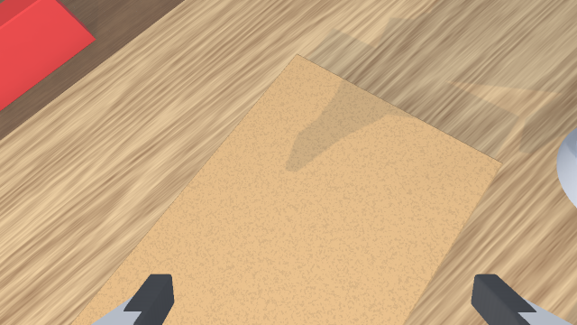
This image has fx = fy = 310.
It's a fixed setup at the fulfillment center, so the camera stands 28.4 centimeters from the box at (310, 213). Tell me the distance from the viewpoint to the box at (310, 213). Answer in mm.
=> 284mm
